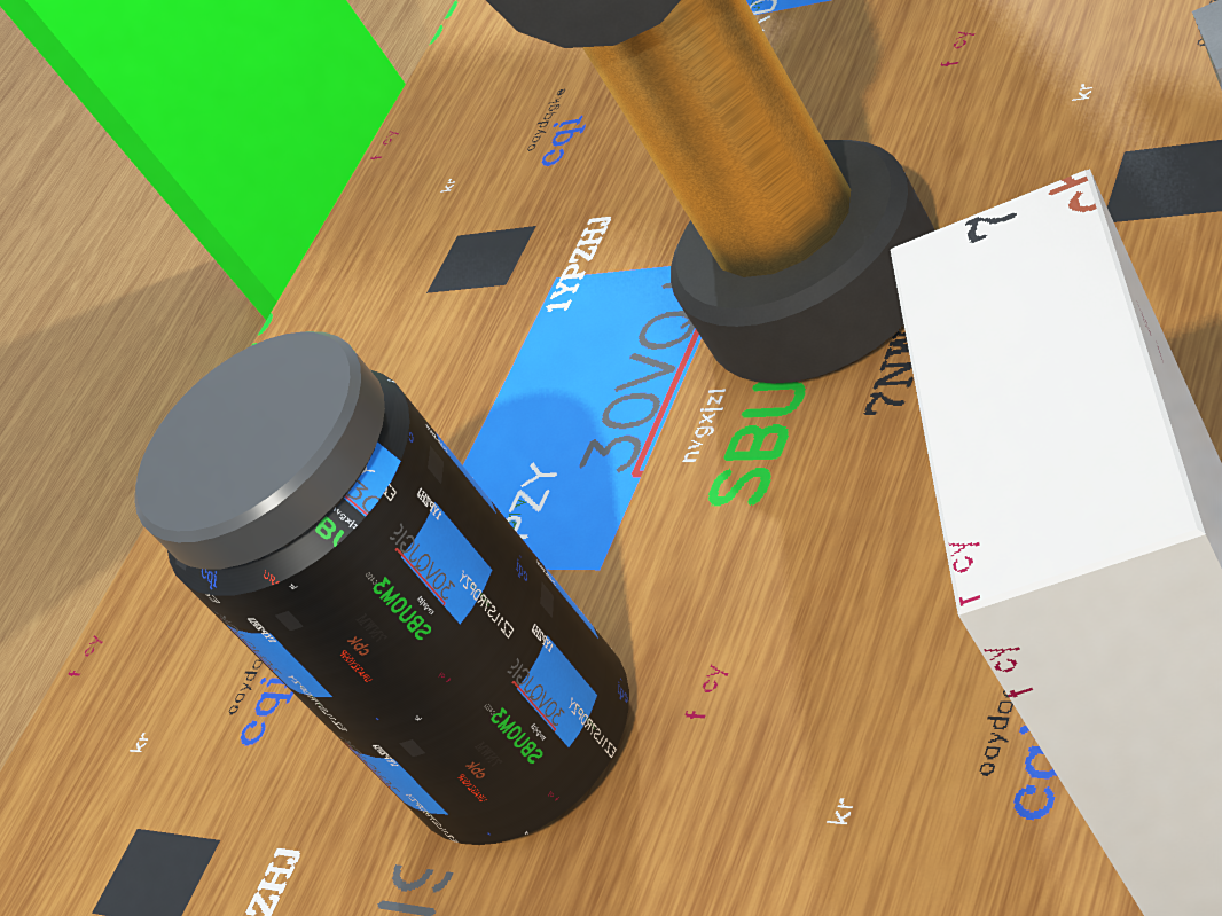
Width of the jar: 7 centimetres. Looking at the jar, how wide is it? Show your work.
Physical size ≈ 7.0 cm, as given
Answer: 7.0 cm
